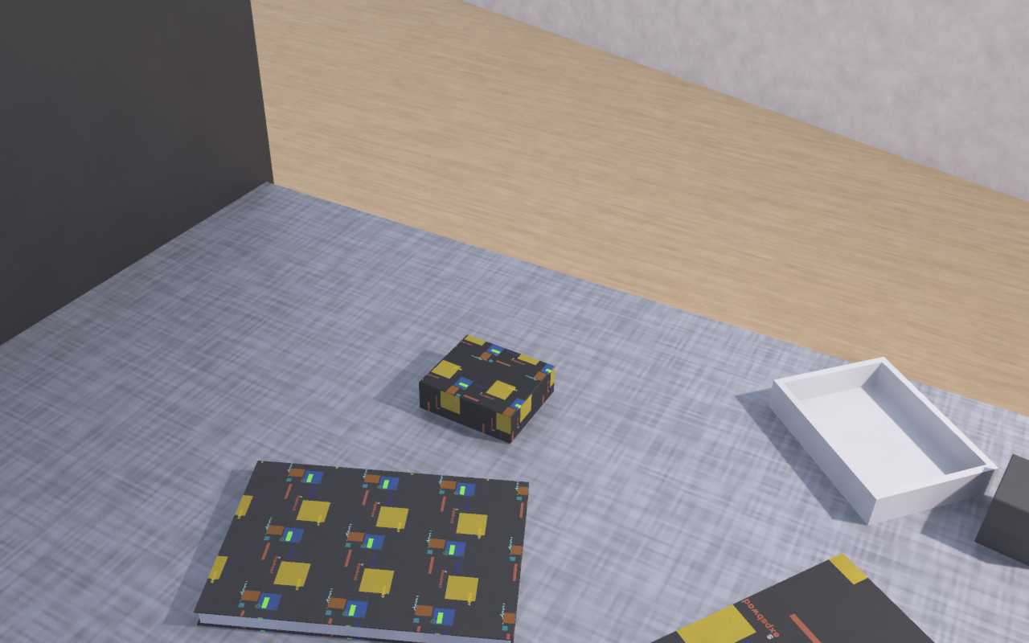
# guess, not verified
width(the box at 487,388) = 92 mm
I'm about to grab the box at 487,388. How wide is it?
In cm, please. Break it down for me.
Distance: about 79.2 cm
Opposite edges: (435, 366), (539, 407)
Size in pixels = sqrt((539 - 435)^2 + (407 - 366)^2) = 112 px
Focal length: about 990 px
Real size = distance * size in pixels / focal length = 79.2 * 112 / 990 = 9.0 cm
